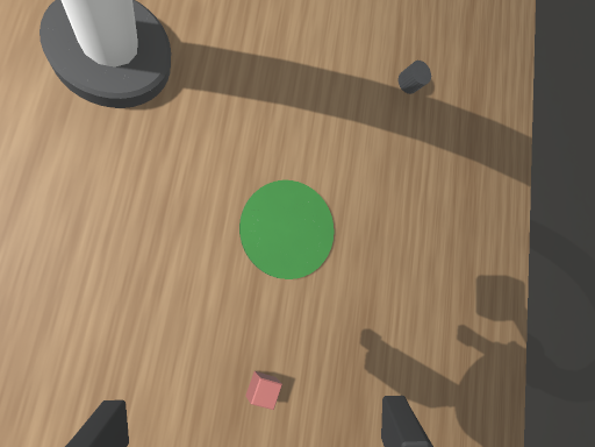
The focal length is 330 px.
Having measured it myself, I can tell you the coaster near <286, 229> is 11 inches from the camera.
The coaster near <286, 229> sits 11 inches from the camera.
